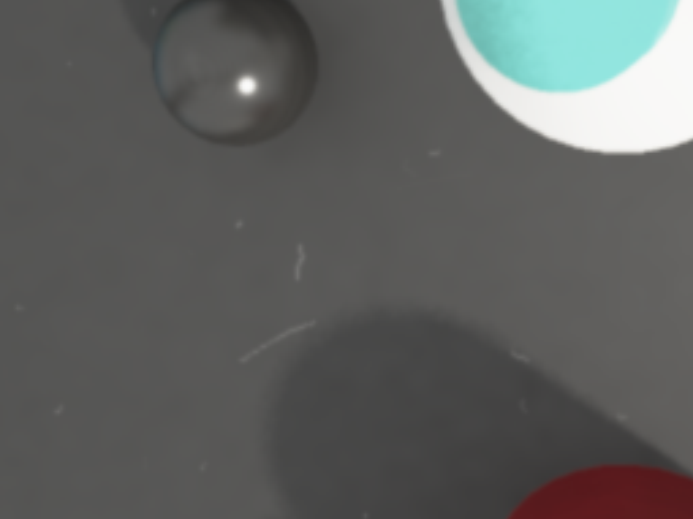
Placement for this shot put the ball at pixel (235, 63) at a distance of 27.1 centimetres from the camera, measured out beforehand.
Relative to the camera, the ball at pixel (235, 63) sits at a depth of 27.1 centimetres.
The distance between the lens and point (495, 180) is 29.3 centimetres.
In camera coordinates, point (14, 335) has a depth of 36.2 centimetres.
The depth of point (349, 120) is 30.4 centimetres.
